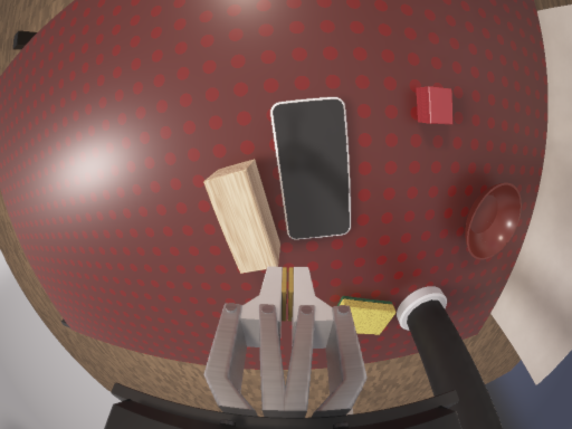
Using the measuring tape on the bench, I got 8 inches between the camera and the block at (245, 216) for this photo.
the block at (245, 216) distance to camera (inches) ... 8
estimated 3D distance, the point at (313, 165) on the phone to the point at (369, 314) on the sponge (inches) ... 8
